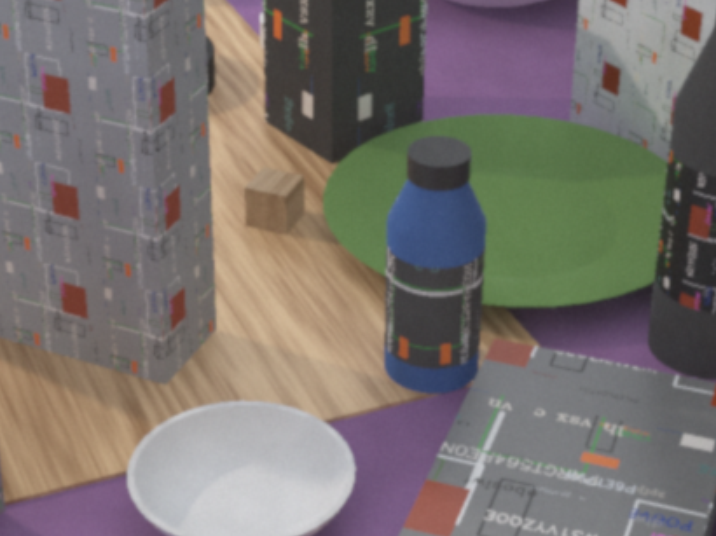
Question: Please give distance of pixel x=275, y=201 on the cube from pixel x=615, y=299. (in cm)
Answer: ~19.6 cm

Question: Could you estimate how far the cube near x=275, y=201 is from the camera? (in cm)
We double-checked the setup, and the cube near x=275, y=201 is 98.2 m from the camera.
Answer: About 98.2 cm, going by the photo. Is 98.2 m a typo?

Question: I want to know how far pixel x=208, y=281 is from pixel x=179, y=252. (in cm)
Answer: 4.4 cm

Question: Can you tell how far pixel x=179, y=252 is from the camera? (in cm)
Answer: Roughly 84.8 cm from the viewpoint.

